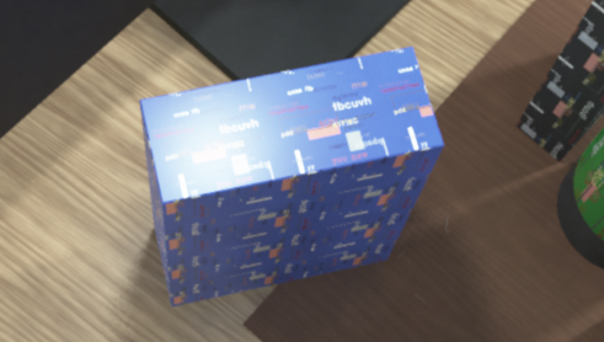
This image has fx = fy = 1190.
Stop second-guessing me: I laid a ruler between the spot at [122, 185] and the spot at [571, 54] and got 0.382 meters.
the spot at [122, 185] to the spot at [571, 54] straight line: 0.382 meters
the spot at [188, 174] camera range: 0.735 meters
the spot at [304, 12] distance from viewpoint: 1.059 meters
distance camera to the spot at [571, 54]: 0.903 meters
